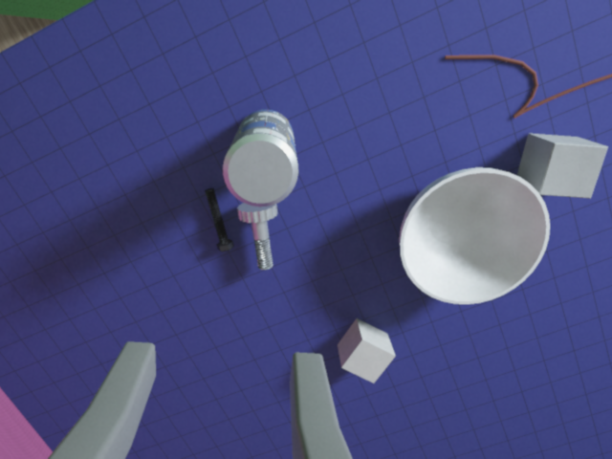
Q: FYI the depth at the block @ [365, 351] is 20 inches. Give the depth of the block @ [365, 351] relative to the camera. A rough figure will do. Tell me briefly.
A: I'll go with the given 20 inches.
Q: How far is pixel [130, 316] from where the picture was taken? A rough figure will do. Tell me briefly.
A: That's 21 inches.
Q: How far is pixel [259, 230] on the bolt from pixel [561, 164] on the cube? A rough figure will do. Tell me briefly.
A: 11 inches
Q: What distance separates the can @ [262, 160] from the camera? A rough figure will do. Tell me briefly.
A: 13 inches.
